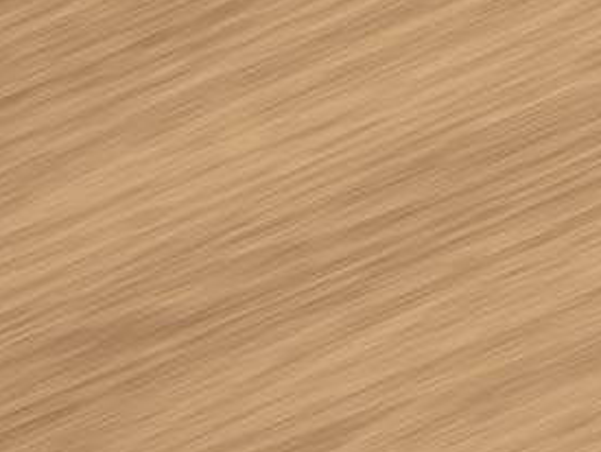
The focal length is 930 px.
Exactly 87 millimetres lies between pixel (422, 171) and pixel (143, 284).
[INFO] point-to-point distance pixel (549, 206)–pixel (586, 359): 47 millimetres
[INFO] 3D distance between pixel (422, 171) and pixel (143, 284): 87 millimetres
